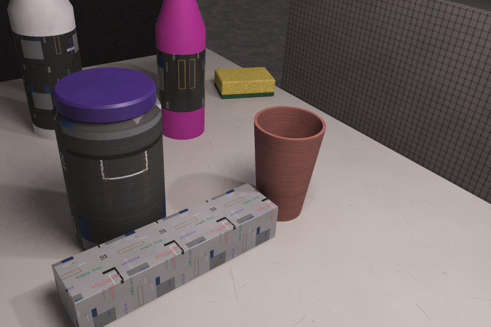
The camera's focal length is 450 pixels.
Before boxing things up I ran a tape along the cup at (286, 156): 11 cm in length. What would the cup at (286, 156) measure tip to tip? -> 11 cm
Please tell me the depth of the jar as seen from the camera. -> ~39.1 cm
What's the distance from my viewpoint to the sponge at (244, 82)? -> ~79.5 cm
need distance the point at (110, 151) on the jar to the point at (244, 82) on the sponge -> ~44 cm
